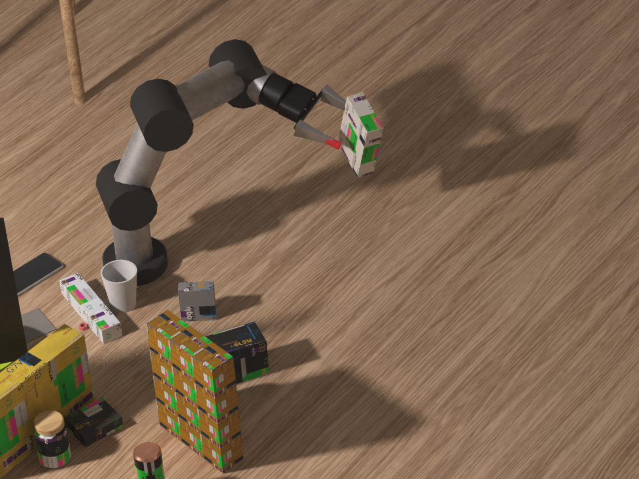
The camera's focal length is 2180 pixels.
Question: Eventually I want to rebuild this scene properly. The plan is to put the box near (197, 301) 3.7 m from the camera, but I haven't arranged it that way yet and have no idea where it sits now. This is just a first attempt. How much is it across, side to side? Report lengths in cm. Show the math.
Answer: Depth ≈ 451.2 cm
Edges: (179, 302), (215, 300)
Size in pixels = √((215 − 179)² + (302 − 300)²) = 36 px
True size = depth × size in pixels / focal length = 451.2 × 36 / 2180 = 7.5 cm
